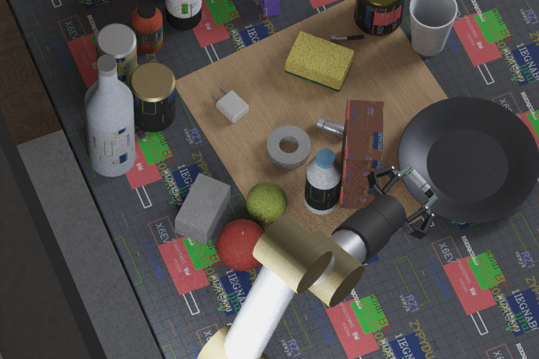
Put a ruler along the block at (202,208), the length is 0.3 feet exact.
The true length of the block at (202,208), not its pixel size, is 0.3 feet.
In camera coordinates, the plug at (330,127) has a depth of 12 feet.
